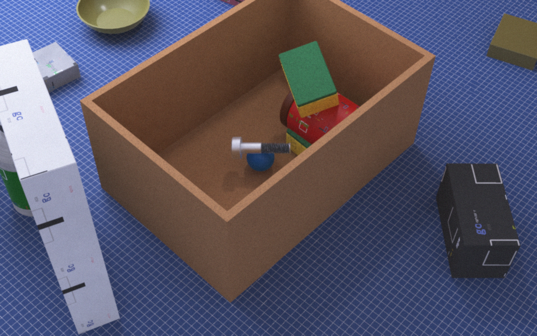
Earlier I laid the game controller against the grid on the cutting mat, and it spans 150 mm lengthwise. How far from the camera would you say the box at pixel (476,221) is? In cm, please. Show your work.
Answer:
Physical size ≈ 15.1 cm
Edges: (466, 163), (489, 277)
Apparent size = √((489 − 466)² + (277 − 163)²) = 116 px
Focal length ≈ 730 px
Distance from the camera = focal length × physical size / apparent size = 730 × 15.1 / 116 = 95.0 cm
